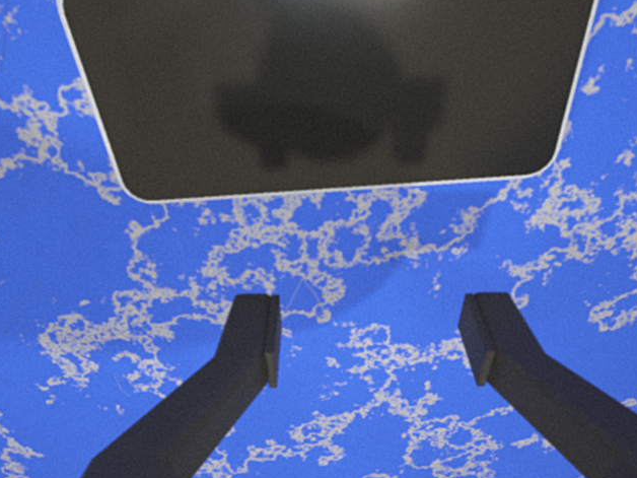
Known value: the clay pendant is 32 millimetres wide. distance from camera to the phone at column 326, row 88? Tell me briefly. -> Somewhere near 136 millimetres.
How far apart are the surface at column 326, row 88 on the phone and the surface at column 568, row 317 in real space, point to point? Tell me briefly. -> The distance is about 150 millimetres.
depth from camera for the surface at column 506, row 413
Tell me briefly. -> Maybe 248 millimetres.
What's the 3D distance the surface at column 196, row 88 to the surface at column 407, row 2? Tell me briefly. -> My estimate is 62 millimetres.
